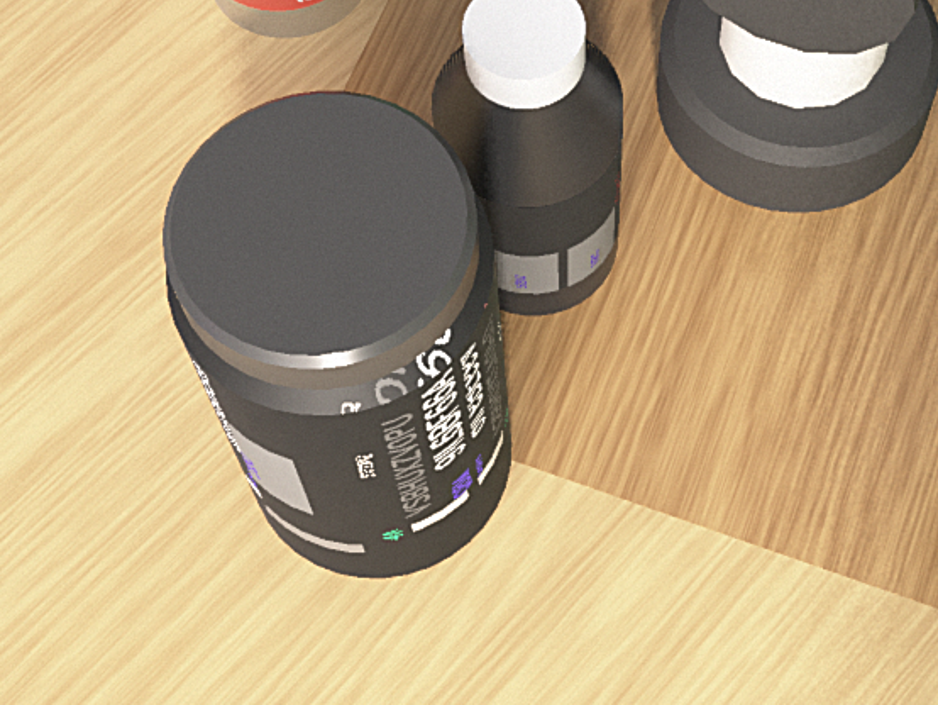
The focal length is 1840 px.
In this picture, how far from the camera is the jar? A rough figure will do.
About 38 cm.
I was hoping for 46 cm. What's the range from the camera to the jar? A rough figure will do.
About 38 cm.
